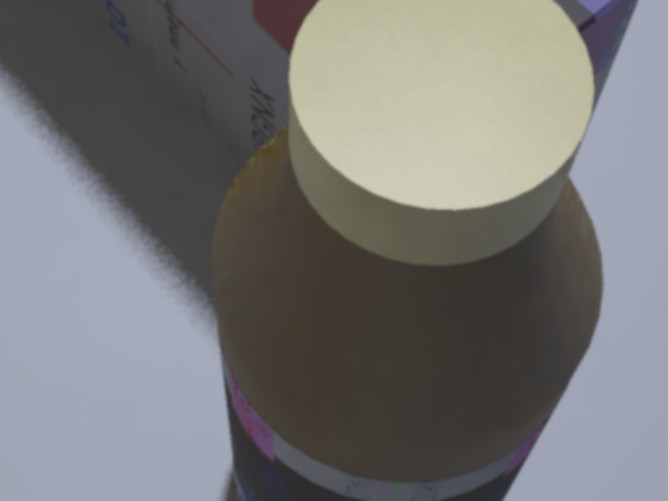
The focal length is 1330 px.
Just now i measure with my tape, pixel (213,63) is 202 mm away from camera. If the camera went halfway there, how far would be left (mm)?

101 mm

